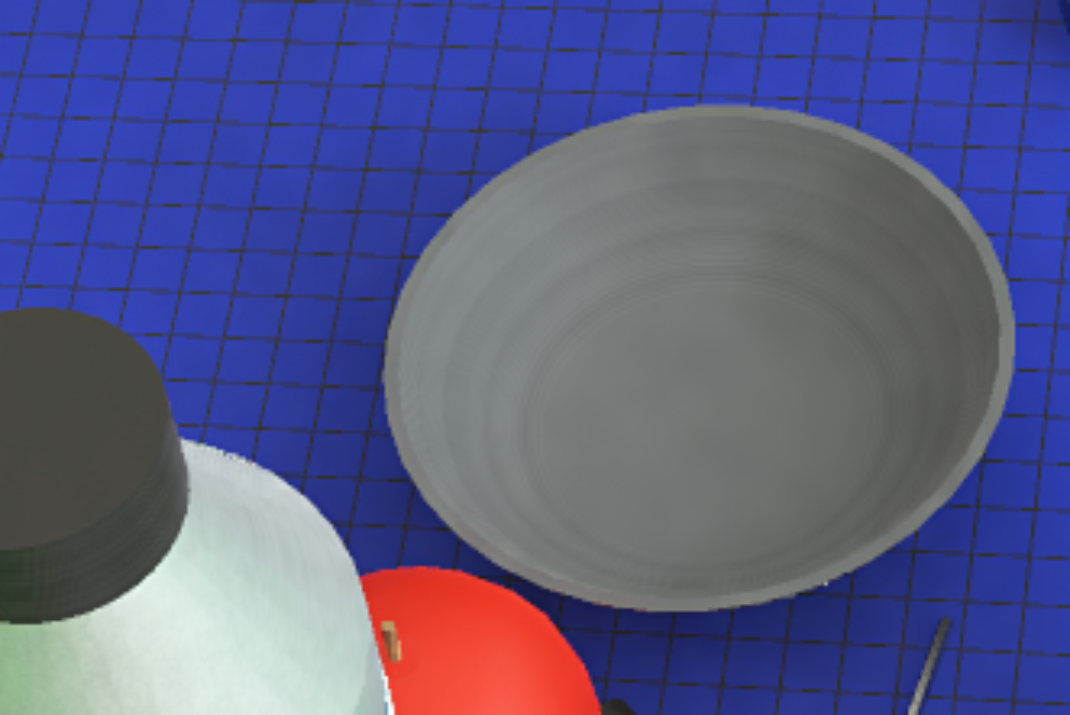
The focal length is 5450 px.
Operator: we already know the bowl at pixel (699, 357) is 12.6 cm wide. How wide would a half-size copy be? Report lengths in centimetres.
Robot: 6.3
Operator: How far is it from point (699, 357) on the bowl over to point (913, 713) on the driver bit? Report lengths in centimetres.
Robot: 9.9
